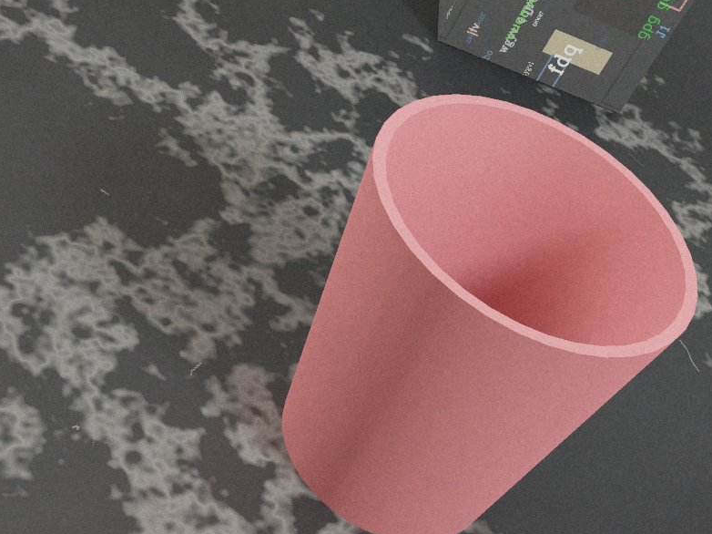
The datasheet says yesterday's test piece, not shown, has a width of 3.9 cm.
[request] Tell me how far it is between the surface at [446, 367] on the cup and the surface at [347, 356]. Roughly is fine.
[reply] 3 cm
